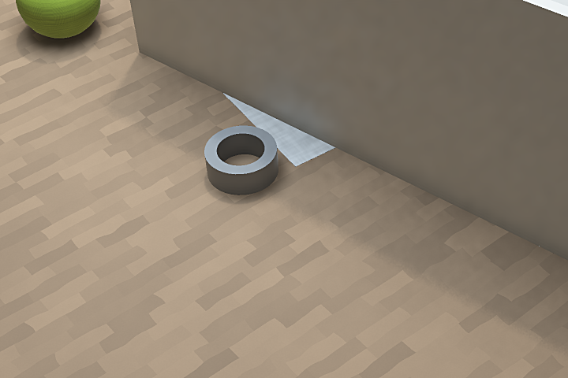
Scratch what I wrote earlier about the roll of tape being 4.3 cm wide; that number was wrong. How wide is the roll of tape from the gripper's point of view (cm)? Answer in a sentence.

The width of the roll of tape is 4.6 cm.

